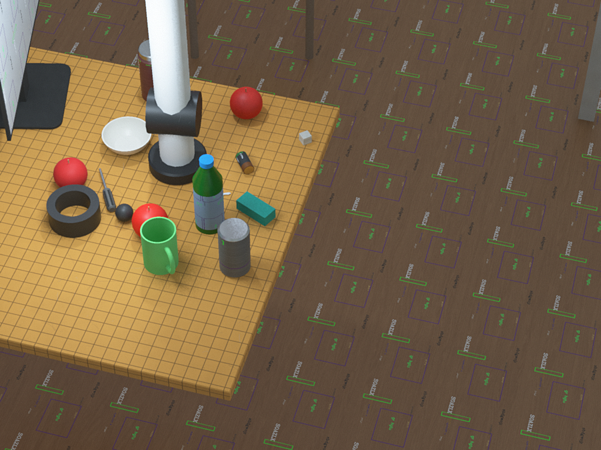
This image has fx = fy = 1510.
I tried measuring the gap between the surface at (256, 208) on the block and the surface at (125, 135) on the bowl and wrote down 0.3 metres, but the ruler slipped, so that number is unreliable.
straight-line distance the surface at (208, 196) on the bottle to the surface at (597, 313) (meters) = 1.6
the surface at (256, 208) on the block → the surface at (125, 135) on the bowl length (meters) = 0.4
